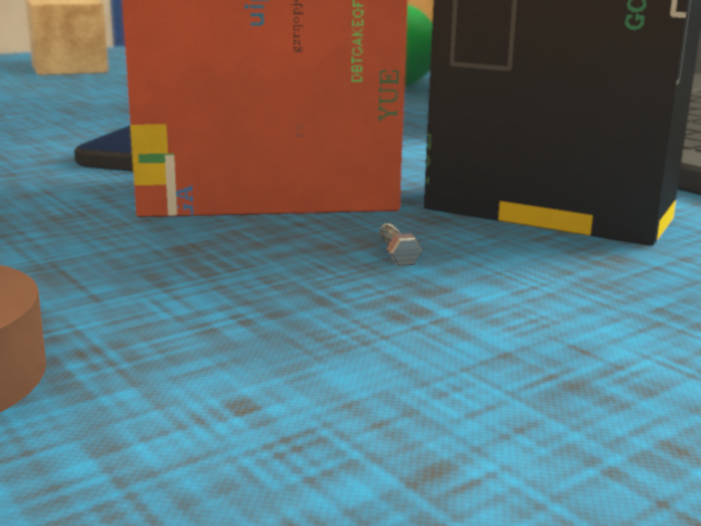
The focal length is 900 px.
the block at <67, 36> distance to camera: 658 millimeters.
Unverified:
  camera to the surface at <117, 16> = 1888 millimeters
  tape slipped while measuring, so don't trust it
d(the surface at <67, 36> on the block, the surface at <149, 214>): 380 millimeters.
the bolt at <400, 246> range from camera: 287 millimeters.
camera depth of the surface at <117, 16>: 3026 millimeters.
